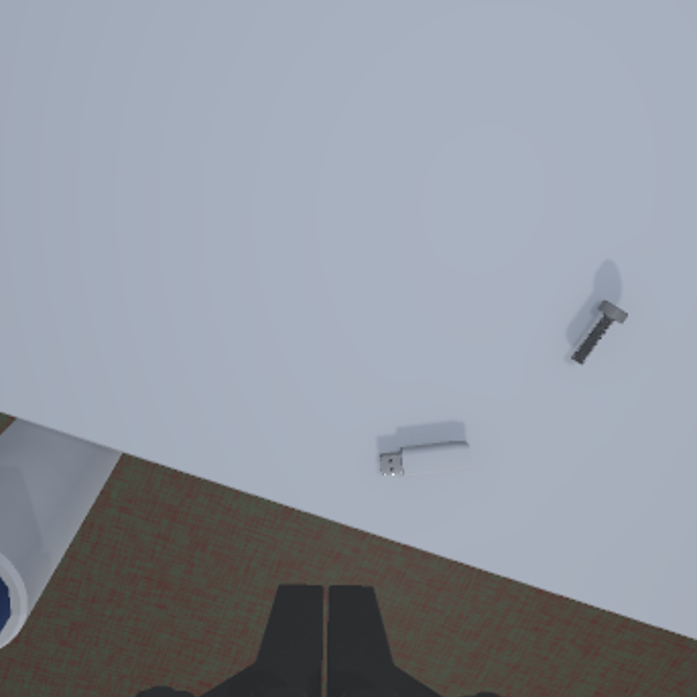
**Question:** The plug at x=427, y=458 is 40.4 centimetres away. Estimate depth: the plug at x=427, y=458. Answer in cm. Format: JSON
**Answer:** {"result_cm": 40.4}

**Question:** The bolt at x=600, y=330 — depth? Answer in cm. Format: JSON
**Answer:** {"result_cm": 38.6}

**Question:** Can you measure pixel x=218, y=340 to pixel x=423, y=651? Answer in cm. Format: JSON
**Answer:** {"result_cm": 114}

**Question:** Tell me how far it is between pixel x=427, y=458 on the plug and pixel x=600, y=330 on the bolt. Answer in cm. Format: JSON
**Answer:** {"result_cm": 11.6}

